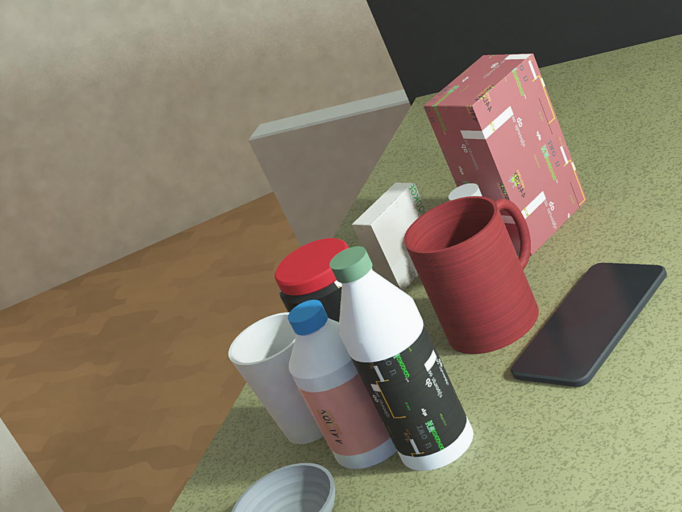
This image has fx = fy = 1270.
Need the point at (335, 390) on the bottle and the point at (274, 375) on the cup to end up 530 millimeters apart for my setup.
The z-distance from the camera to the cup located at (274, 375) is 1078 millimeters.
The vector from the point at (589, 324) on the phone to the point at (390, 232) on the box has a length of 253 millimeters.
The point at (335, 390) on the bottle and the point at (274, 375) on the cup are 77 millimeters apart.
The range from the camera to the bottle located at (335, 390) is 1021 millimeters.
